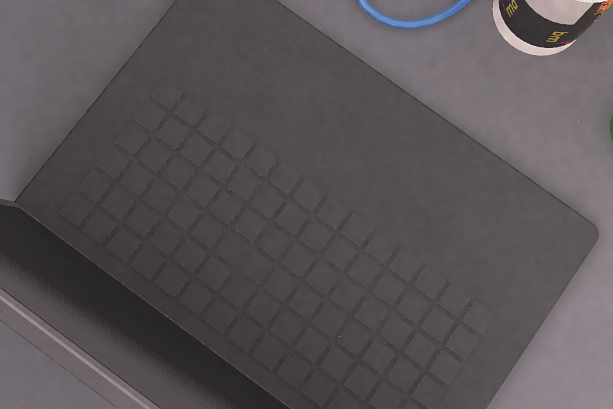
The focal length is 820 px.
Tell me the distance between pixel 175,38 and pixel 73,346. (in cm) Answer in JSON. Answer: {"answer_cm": 27.4}
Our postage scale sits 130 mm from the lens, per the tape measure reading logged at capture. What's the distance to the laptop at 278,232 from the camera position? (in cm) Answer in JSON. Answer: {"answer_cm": 52.3}
